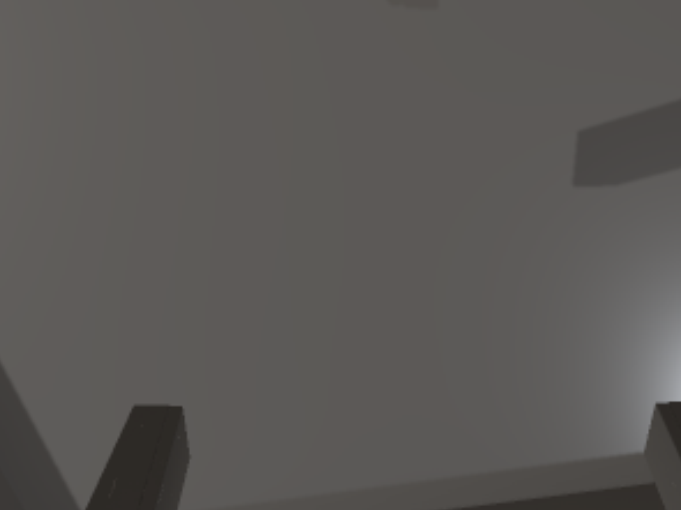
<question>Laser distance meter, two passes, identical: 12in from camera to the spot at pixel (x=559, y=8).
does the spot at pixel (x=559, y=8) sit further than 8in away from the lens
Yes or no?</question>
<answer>Yes.</answer>
